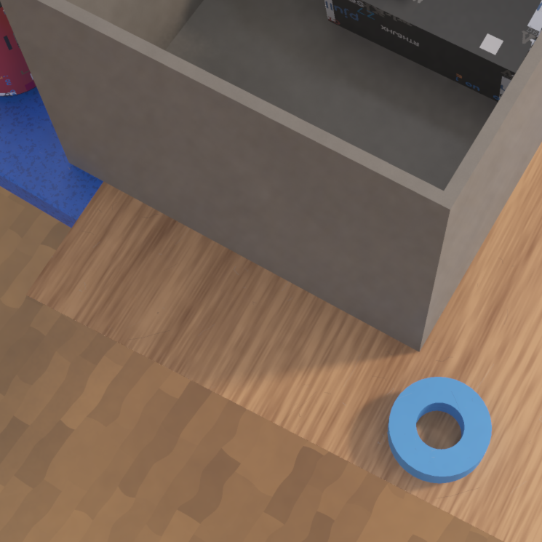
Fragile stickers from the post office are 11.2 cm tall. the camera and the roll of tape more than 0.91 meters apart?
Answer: No.
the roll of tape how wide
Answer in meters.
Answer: 0.067 meters.
